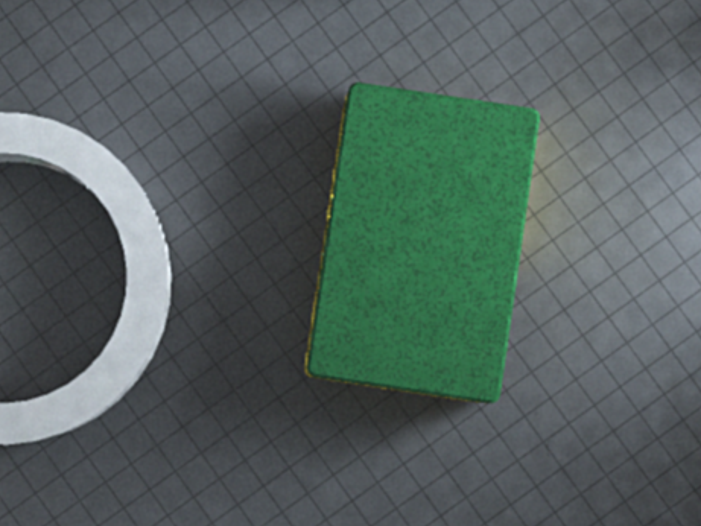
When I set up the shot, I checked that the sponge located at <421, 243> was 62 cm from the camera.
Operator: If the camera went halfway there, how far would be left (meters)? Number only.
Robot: 0.31
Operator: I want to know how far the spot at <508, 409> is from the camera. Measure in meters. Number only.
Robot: 0.649
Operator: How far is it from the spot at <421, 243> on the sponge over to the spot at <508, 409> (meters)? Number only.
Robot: 0.066
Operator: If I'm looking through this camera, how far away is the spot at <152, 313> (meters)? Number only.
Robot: 0.622
